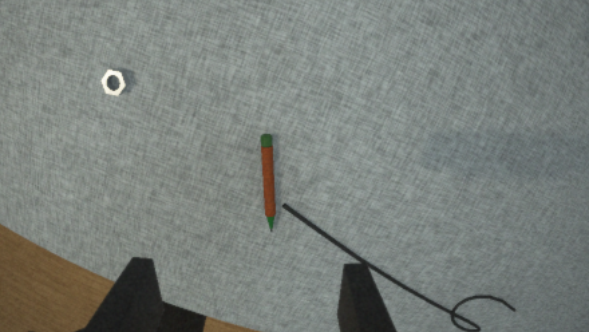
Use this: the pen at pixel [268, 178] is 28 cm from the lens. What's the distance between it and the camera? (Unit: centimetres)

28 cm from the camera.

